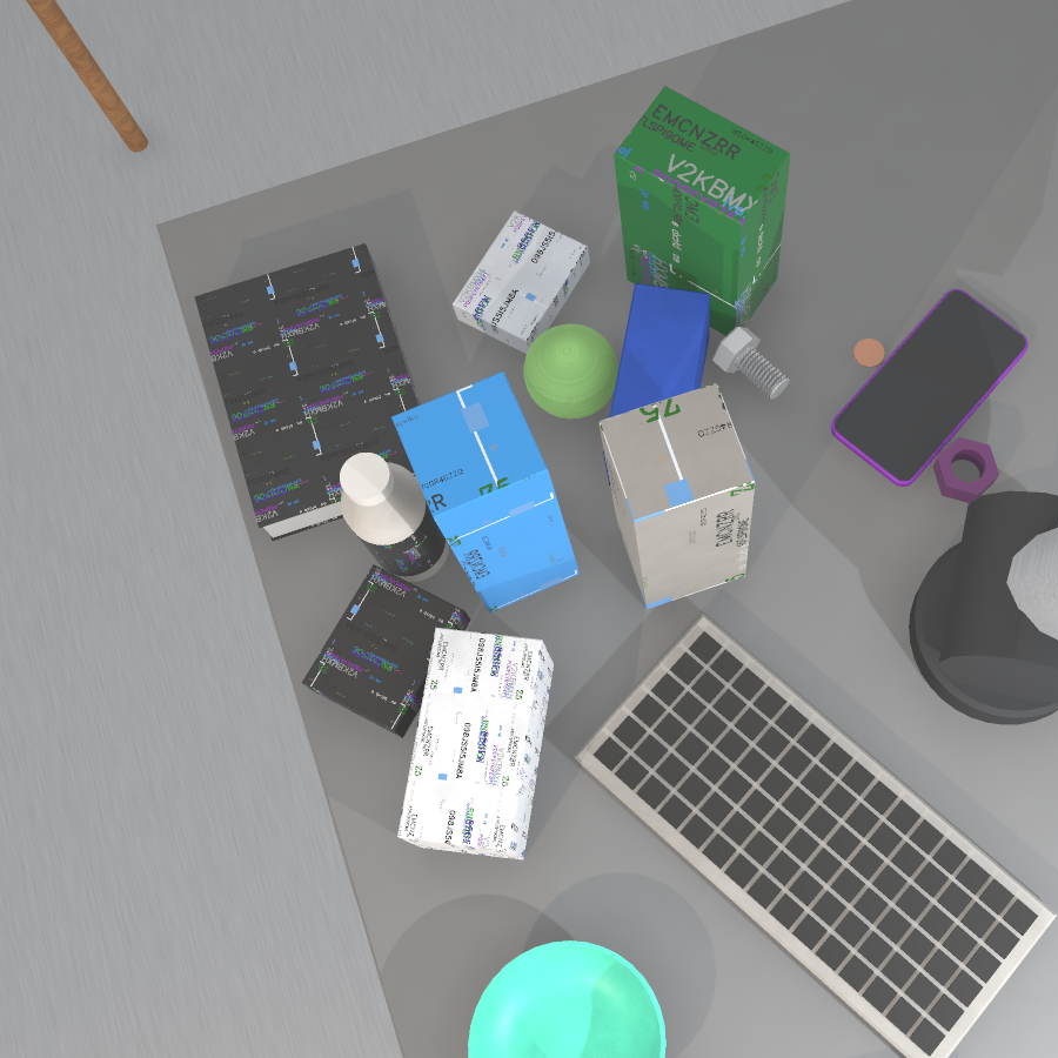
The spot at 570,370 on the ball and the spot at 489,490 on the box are 20.3 centimeters apart.
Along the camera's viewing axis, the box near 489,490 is 76.2 centimeters out.
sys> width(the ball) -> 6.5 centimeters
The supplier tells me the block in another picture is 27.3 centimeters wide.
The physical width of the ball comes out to 6.5 centimeters.
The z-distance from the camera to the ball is 94.8 centimeters.
